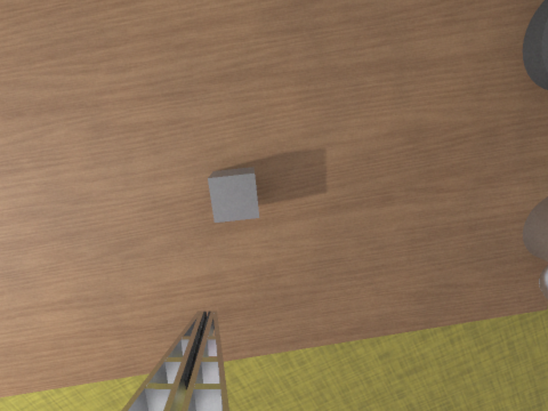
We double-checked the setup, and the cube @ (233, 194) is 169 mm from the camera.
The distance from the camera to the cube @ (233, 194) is 169 mm.
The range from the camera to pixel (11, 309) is 205 mm.
